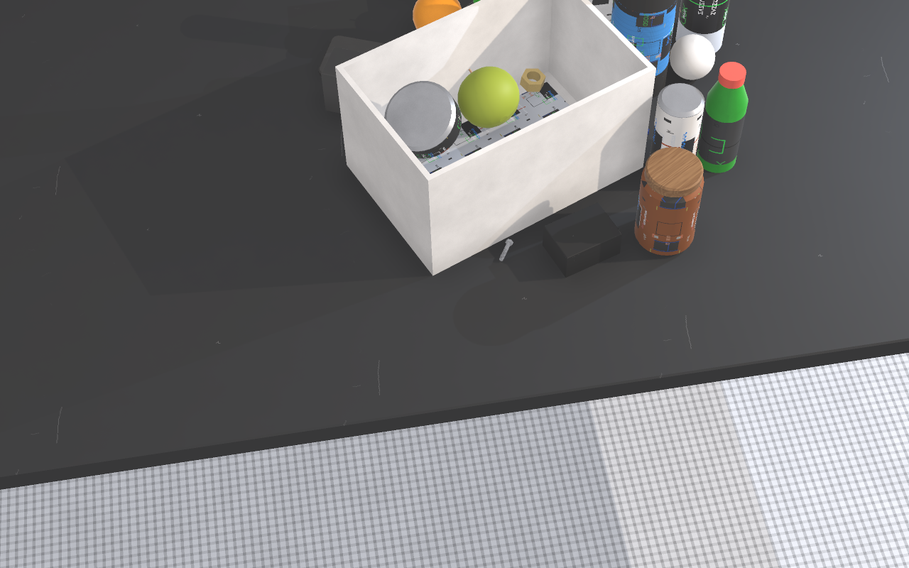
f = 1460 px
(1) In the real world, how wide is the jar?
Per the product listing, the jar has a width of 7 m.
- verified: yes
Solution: Roughly 7 cm. The 7 m figure must have the wrong number or unit.
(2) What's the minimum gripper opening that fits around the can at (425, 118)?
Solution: Around 7 cm
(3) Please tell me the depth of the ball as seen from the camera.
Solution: Around 181 cm
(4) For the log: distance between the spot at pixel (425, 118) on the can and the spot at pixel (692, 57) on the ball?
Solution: Around 38 cm
